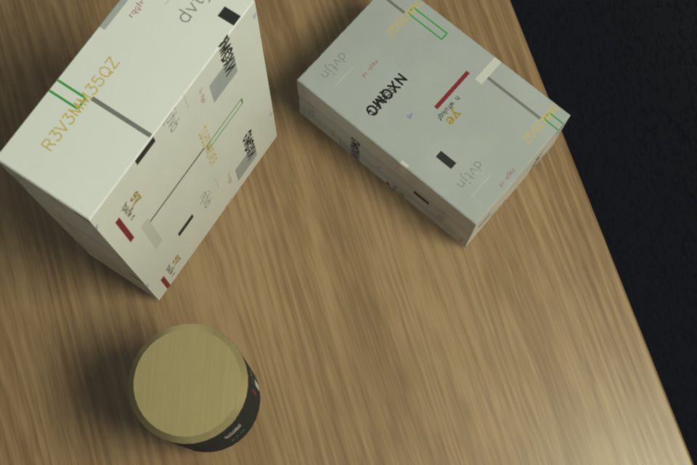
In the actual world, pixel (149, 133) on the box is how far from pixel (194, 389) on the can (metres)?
0.167
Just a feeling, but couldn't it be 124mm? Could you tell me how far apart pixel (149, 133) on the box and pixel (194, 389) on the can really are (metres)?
0.167
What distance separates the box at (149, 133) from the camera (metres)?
0.551
